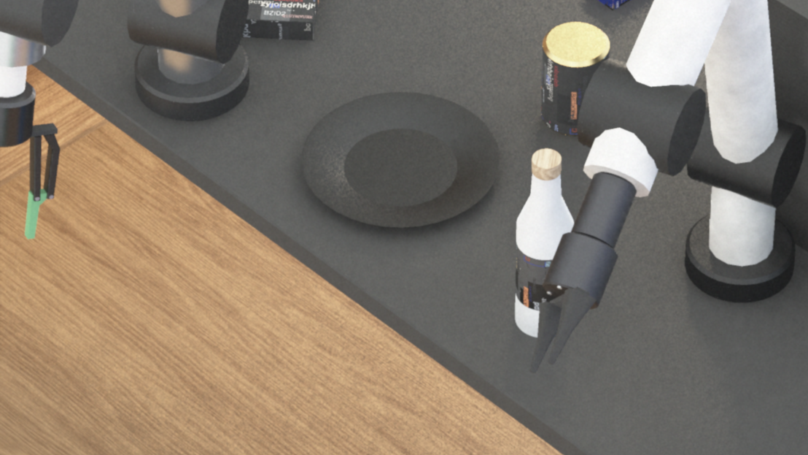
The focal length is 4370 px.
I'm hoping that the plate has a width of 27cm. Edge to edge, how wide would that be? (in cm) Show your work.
Depth ≈ 480.5 cm
Endpoints: (301, 159), (499, 159)
Size in pixels = 499 - 301 = 198 px
Actual size = depth * size in pixels / focal length = 480.5 * 198 / 4370 = 21.8 cm
